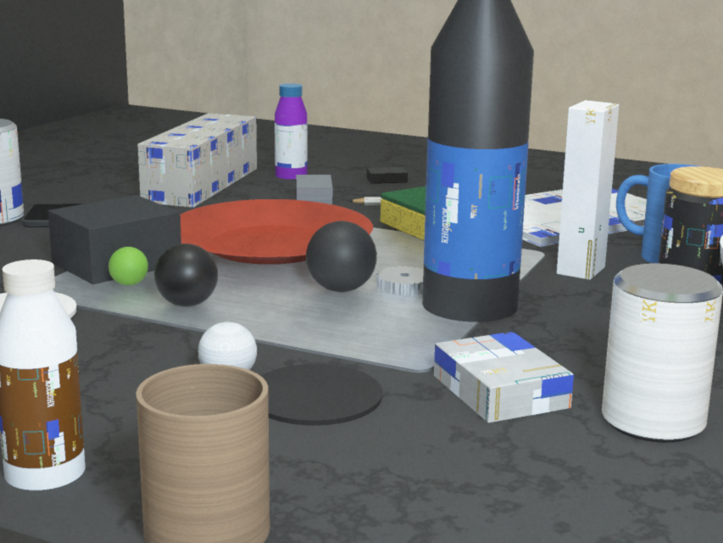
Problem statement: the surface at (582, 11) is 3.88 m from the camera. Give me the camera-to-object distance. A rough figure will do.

3.88 m

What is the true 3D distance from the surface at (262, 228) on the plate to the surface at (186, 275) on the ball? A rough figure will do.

0.28 m

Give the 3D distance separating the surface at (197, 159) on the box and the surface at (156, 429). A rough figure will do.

0.81 m

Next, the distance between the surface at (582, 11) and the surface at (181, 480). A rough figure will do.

3.49 m

